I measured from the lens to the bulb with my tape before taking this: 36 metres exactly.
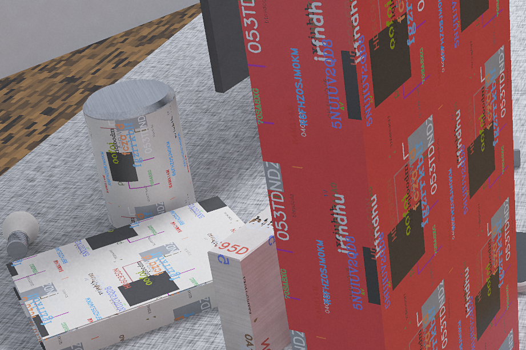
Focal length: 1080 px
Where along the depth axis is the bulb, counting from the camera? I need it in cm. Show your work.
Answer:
36 metres can't be right, so I'll go by the picture.
Actual span ≈ 2.7 cm
Edge pixels: (3, 234), (37, 234)
Span in pixels = 37 − 3 = 34 px
Depth = focal length × actual span / span in pixels = 1080 × 2.7 / 34 = 85.8 cm
